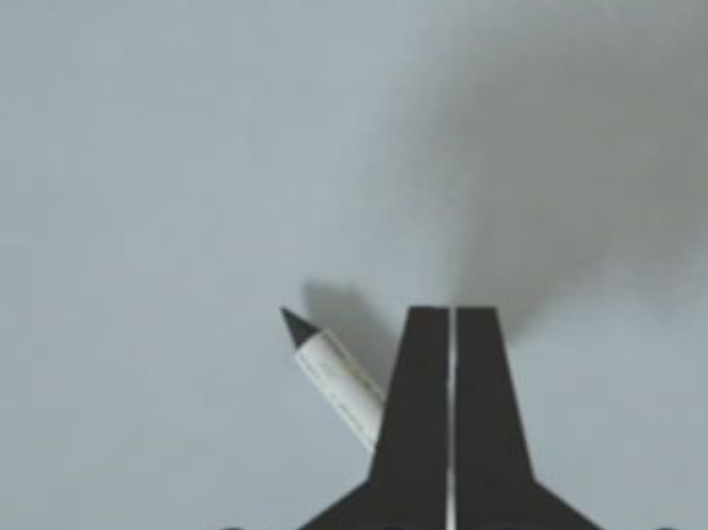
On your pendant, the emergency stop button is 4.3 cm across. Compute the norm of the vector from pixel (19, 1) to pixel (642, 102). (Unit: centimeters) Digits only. 17.3
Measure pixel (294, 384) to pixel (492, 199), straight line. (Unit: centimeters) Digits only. 5.7
